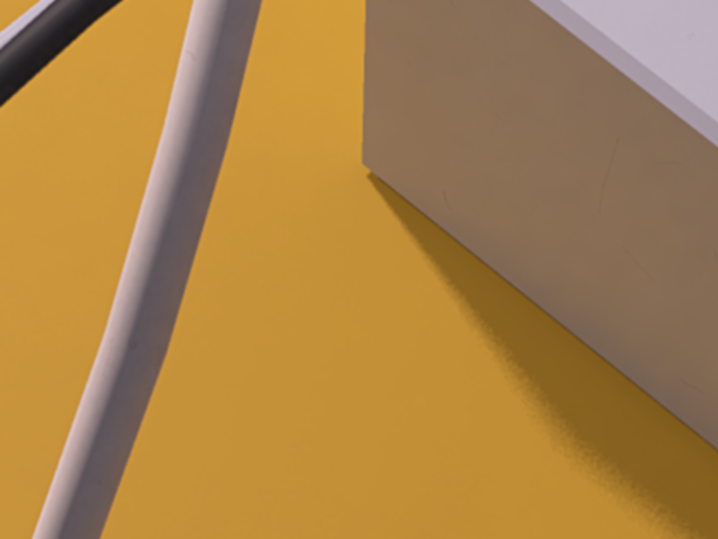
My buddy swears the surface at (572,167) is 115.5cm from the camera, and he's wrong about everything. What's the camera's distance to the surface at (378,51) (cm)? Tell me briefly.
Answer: Somewhere near 88.6cm.
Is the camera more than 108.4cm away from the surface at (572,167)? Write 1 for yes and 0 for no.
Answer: 0
